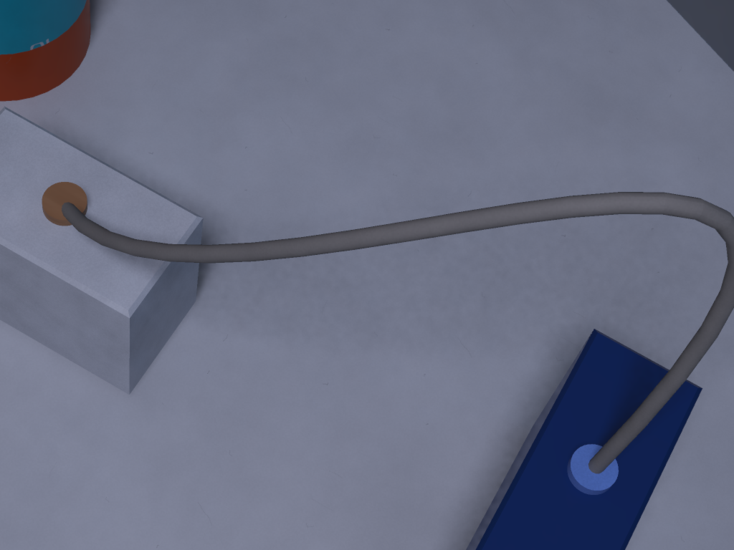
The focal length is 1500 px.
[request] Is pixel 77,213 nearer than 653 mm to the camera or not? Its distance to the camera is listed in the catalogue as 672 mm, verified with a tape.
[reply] nope
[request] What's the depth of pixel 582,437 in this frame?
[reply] 642 mm
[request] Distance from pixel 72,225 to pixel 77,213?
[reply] 18 mm
